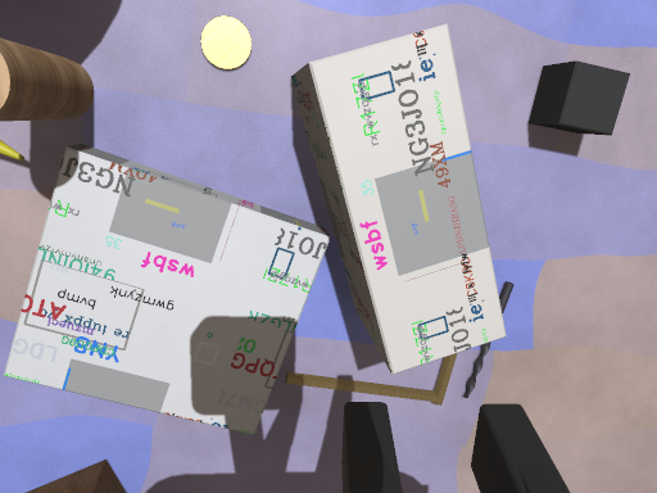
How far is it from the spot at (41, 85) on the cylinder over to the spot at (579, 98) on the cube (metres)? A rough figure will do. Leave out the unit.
0.2

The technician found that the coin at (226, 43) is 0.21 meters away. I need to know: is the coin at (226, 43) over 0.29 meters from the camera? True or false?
False.

